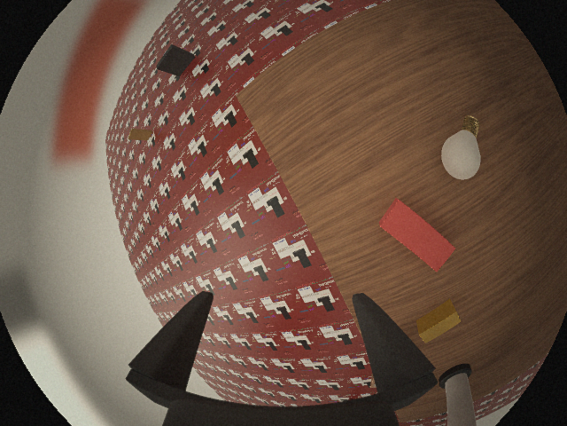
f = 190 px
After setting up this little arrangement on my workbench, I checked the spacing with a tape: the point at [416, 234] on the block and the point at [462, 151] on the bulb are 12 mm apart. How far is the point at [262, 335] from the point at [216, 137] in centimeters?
180 cm

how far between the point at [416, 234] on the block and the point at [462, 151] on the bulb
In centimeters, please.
It looks closer to 12 cm, so I'd double-check that 12 mm.

